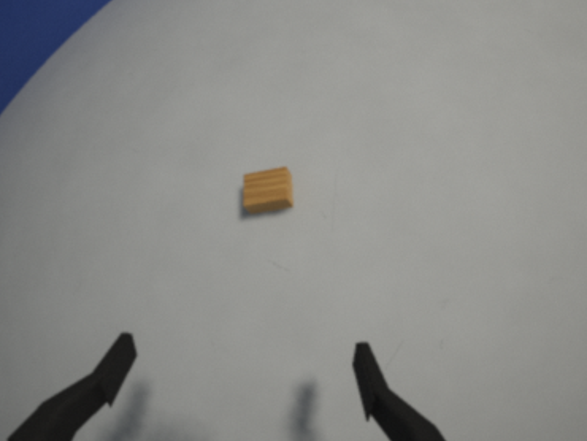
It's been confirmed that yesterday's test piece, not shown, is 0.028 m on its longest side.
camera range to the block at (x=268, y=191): 0.22 m.
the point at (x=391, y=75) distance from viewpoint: 0.245 m.
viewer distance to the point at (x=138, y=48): 0.366 m.
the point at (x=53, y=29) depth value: 0.444 m.
